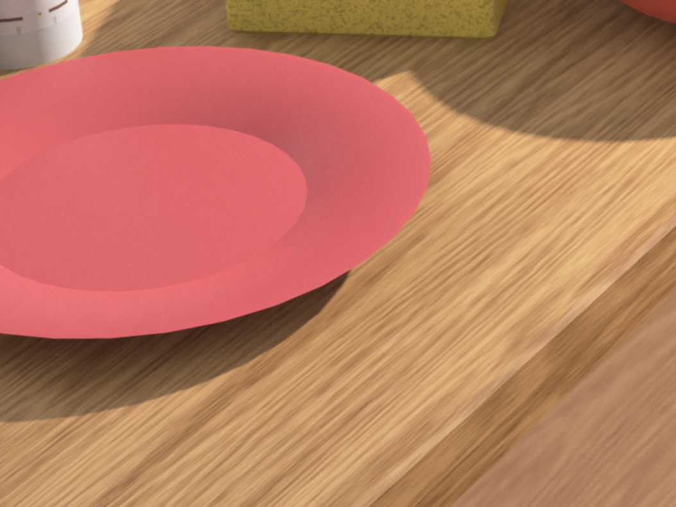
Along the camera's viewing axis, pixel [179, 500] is 26.4 inches out.
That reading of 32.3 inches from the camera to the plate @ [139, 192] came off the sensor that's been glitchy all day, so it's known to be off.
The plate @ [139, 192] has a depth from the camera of 32.2 inches.
